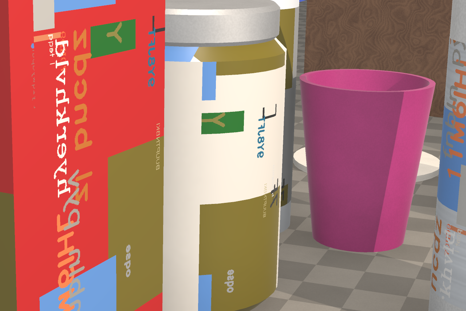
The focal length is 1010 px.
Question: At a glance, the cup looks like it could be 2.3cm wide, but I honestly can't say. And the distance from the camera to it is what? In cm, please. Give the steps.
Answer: True size ≈ 5.9 cm
Endpoints: (306, 157), (419, 163)
Size in the image = sqrt((419 - 306)^2 + (163 - 157)^2) = 113 px
Depth = focal length * true size / size in the image = 1010 * 5.9 / 113 = 52.7 cm
